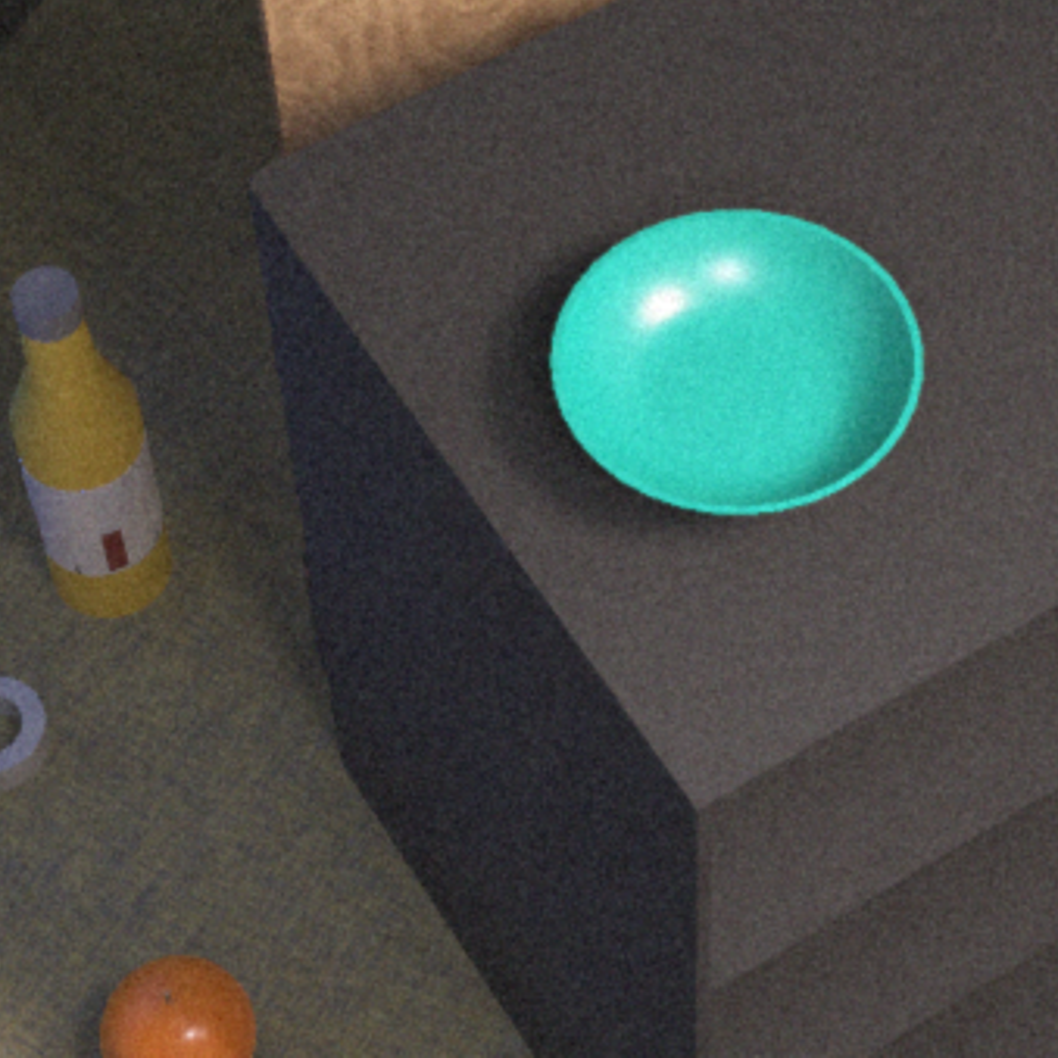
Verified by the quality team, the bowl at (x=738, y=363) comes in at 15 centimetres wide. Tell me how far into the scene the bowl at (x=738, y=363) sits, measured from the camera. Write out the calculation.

Physical span ≈ 15.0 cm (given)
Opposite edges: (553, 362), (922, 362)
Apparent span = 922 − 553 = 369 px
Focal length ≈ 3560 px
Distance = focal length × physical span / apparent span = 3560 × 15.0 / 369 = 144.7 cm
